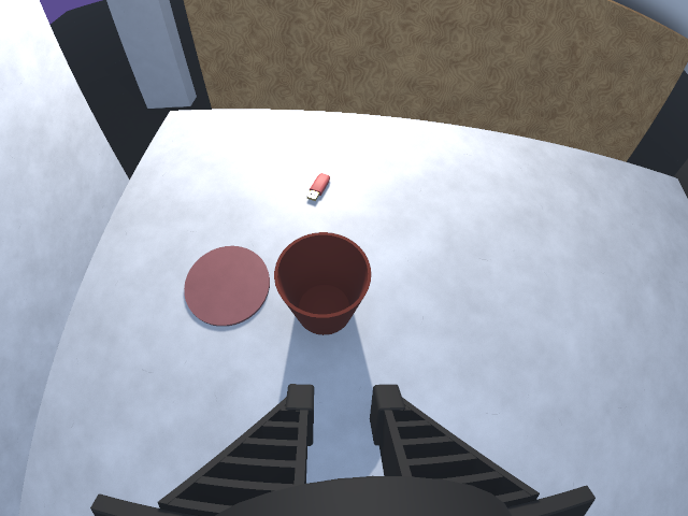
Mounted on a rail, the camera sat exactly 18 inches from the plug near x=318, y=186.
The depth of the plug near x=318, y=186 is 18 inches.
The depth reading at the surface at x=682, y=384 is 13 inches.
